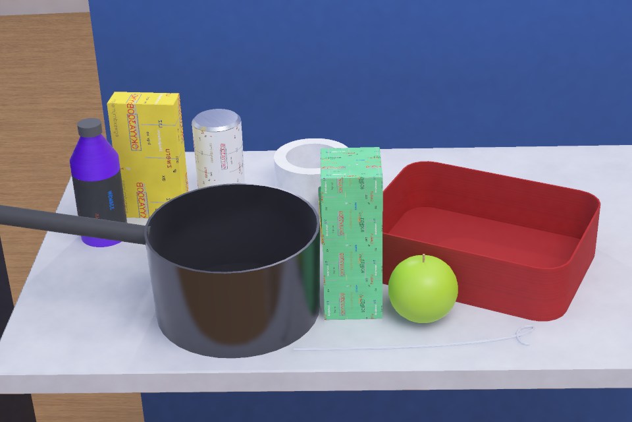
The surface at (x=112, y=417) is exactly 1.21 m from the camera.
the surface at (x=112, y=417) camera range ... 1.21 m
